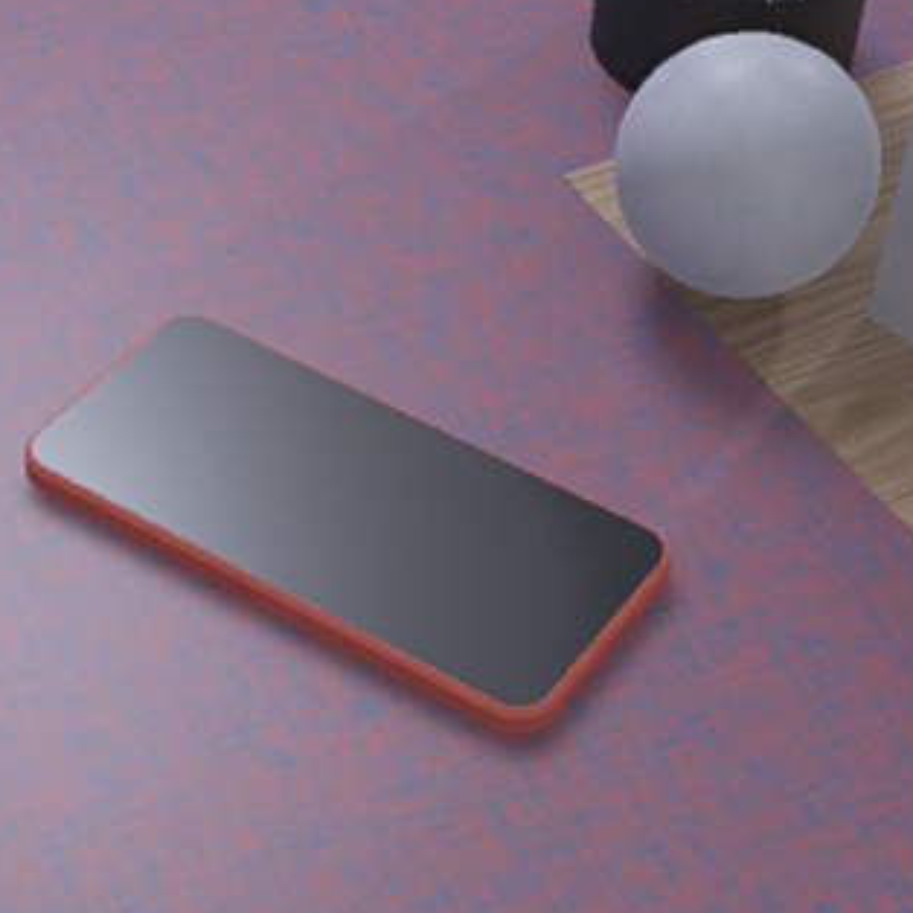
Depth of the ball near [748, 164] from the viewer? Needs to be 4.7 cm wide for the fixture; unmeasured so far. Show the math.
Physical size ≈ 6.5 cm
Endpoints: (652, 259), (841, 70)
Apparent size = √((841 − 652)² + (259 − 70)²) = 267 px
Focal length ≈ 2690 px
Distance = focal length × physical size ÷ apparent size = 2690 × 6.5 ÷ 267 = 65.5 cm
